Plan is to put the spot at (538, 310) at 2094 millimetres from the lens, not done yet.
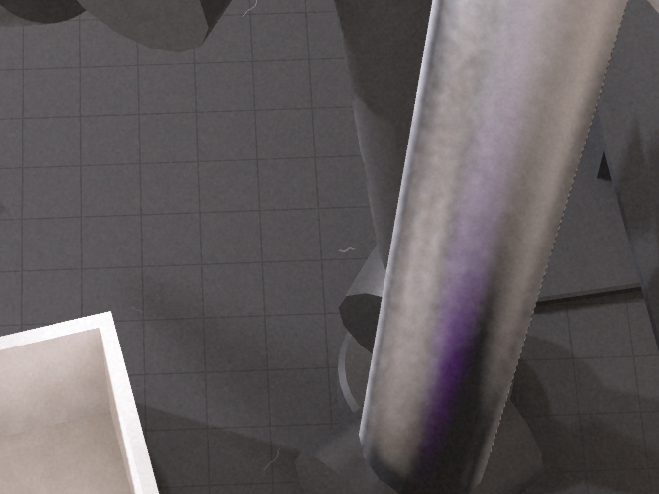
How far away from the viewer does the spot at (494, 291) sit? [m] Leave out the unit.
1.038
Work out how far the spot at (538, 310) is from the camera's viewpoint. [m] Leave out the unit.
1.549
